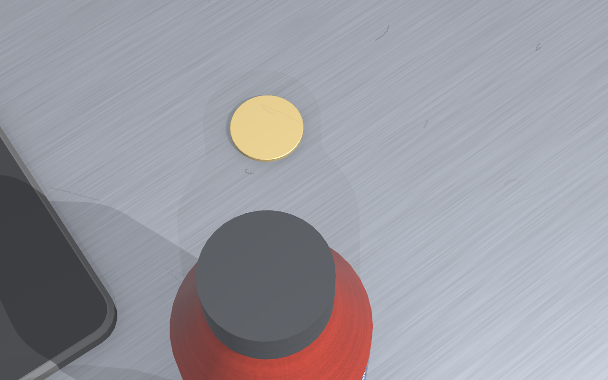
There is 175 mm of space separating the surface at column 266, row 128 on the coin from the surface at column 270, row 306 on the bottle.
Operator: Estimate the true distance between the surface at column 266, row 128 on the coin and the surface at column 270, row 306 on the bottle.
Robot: 175 mm
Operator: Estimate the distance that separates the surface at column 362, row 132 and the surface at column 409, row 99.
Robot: around 25 mm
